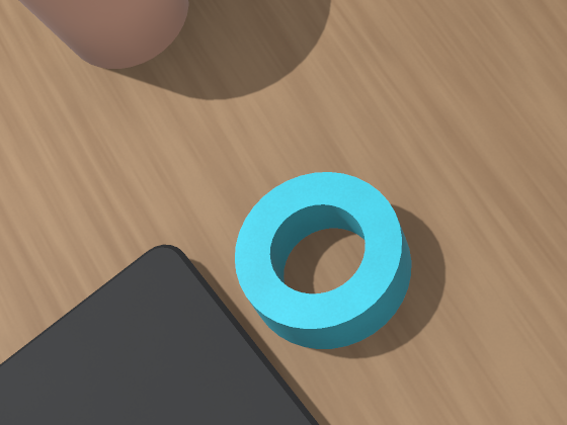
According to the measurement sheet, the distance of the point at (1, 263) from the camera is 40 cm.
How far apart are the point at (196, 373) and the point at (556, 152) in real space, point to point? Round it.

Approx. 11 cm.

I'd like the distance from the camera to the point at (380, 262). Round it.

Approx. 36 cm.

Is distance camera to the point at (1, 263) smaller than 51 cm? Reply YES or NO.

YES.

